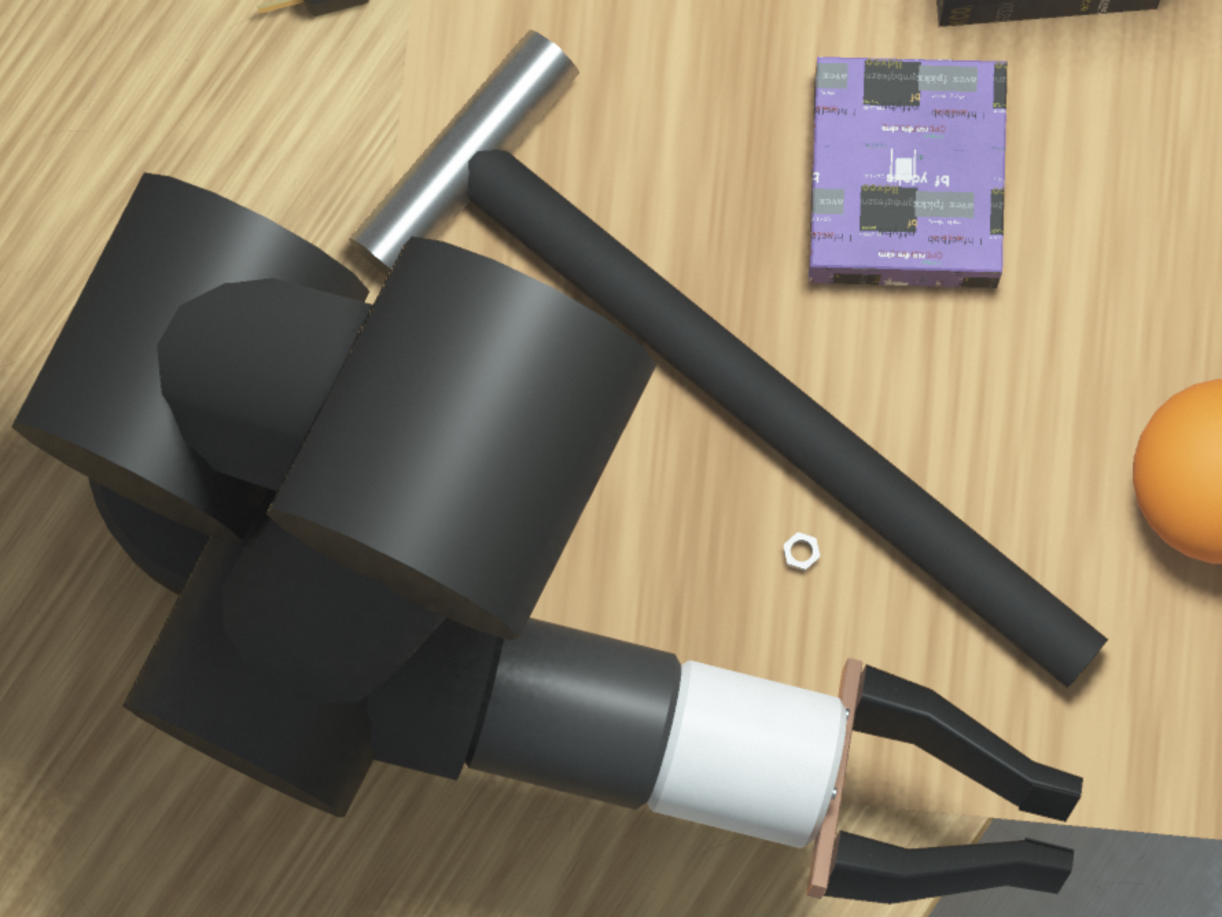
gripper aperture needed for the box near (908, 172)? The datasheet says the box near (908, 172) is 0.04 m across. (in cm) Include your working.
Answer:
Actual size ≈ 4.0 cm, as given
Answer: 4.0 cm
